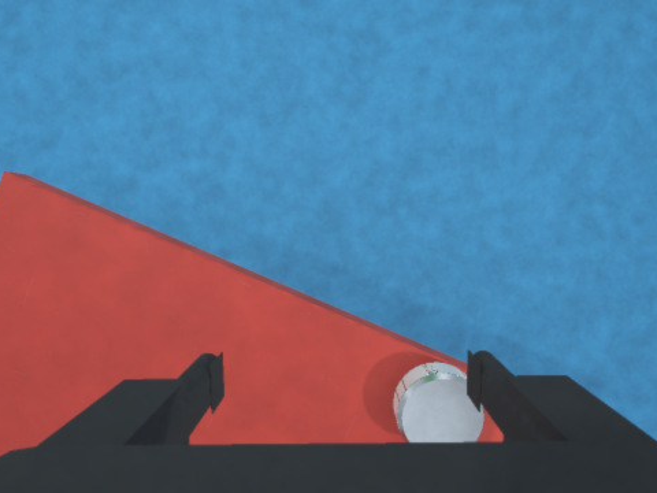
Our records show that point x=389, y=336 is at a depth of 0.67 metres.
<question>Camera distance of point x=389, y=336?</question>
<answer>0.67 metres</answer>
